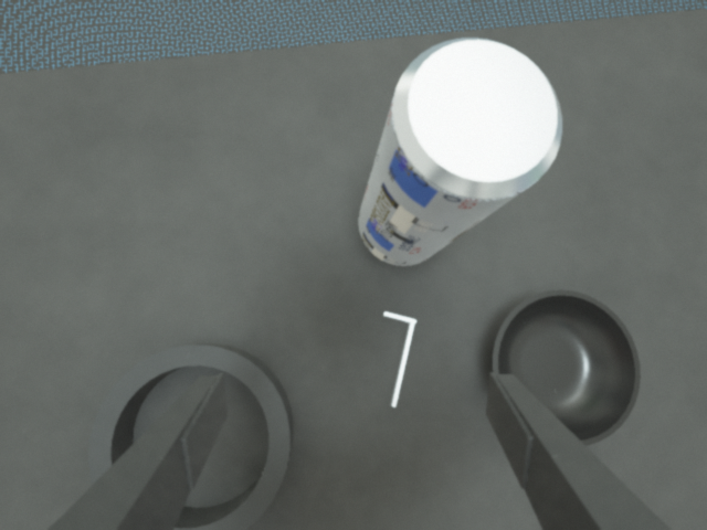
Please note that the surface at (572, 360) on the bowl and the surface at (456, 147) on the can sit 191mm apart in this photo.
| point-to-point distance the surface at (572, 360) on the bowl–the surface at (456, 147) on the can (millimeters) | 191 |
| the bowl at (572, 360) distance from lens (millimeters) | 255 |
